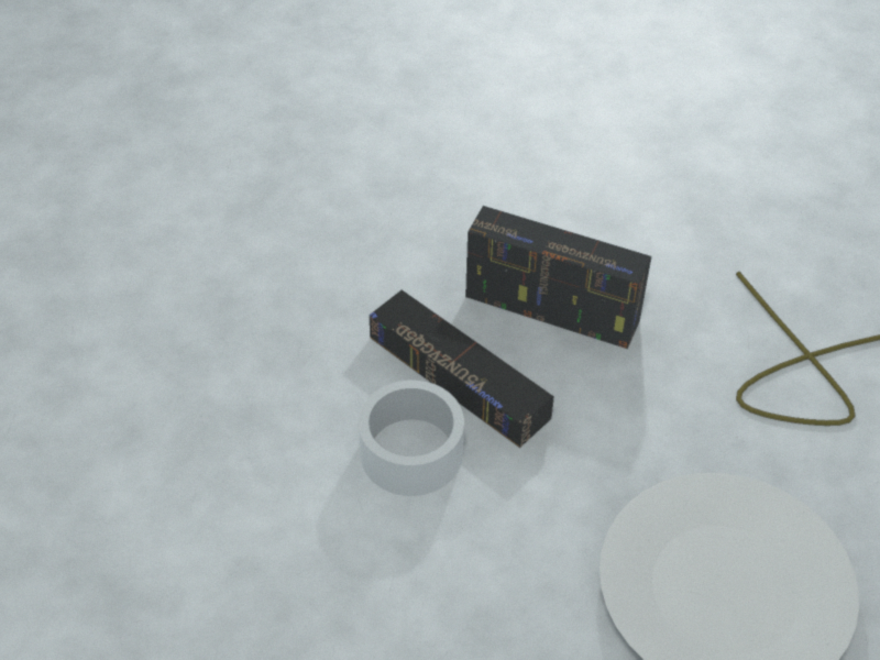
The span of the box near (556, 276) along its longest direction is 0.18 m.
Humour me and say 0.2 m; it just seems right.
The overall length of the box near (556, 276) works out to 0.18 m.
